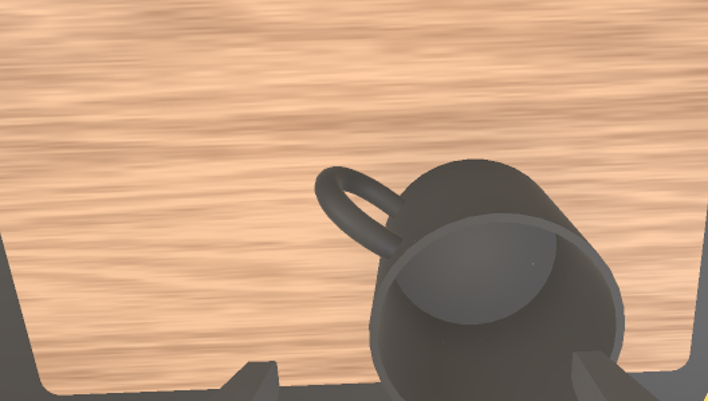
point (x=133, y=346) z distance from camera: 30.2 centimetres
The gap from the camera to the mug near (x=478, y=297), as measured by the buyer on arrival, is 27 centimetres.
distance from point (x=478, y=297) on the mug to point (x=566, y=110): 10 centimetres
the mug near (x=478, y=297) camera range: 27 centimetres
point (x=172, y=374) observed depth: 30.4 centimetres
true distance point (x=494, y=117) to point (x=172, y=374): 21.2 centimetres
